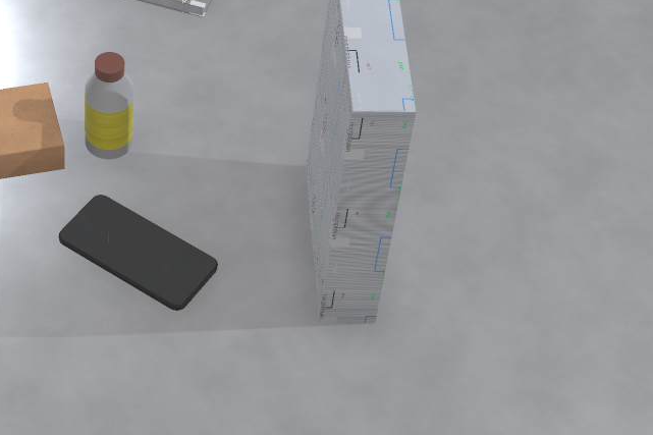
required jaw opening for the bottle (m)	0.05
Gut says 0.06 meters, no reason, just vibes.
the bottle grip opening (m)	0.05
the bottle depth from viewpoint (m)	1.82
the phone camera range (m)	1.78
